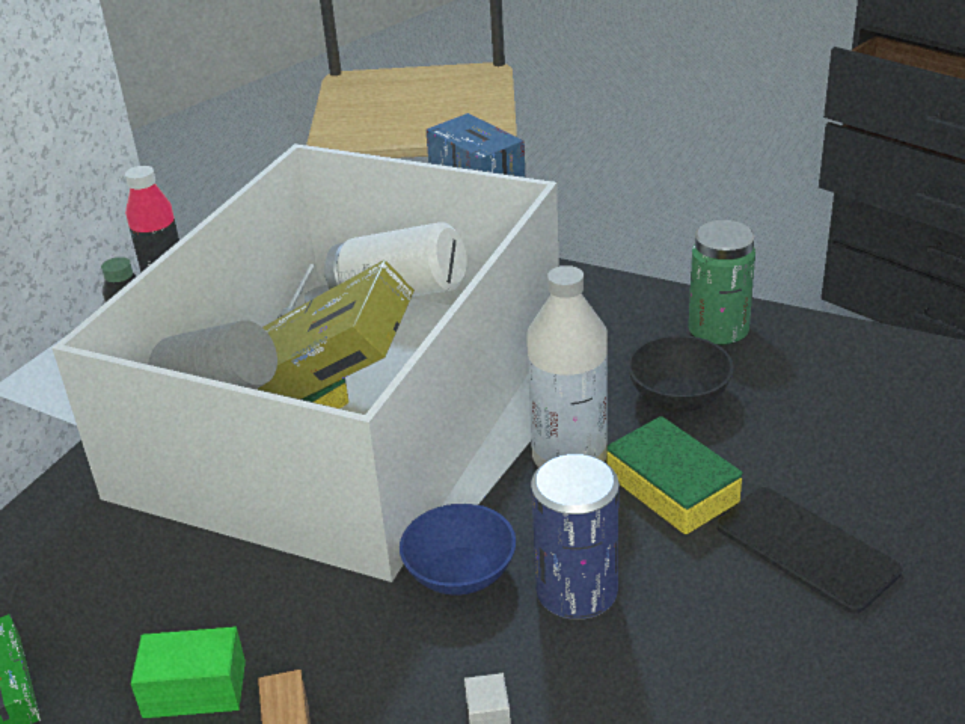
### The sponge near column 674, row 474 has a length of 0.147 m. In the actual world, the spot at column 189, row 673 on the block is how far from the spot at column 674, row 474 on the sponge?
Straight line: 0.58 m.

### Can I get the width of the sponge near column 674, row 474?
0.099 m wide.

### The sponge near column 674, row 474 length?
It's 0.147 m long.

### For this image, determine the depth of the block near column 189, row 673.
That's 1.208 m.

